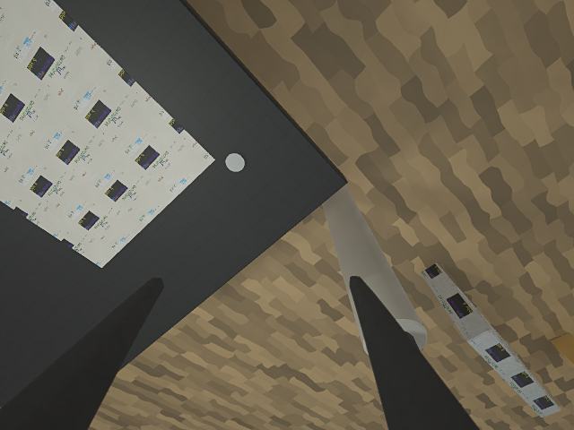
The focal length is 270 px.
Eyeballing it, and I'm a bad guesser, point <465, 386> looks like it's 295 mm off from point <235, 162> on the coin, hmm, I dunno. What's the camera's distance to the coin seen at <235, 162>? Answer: approximately 277 mm
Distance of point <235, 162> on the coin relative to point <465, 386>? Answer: approximately 1877 mm
